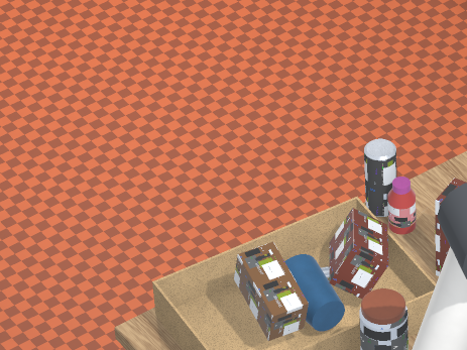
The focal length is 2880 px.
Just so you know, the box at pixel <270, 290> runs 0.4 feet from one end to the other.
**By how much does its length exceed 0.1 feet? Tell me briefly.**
Going by the figure you gave, it's 0.3 feet.

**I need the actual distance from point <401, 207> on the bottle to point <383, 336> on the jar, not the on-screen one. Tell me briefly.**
Straight line: 1 foot.

